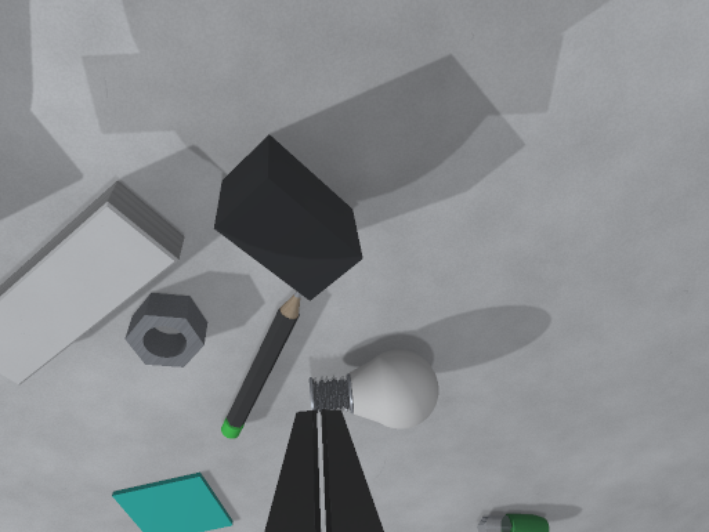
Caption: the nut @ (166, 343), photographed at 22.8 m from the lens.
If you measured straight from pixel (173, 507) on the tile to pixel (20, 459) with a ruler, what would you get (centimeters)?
7.9 centimeters.
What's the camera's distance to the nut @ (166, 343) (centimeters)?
It looks closer to 22.8 centimeters, so I'd double-check that 22.8 m.
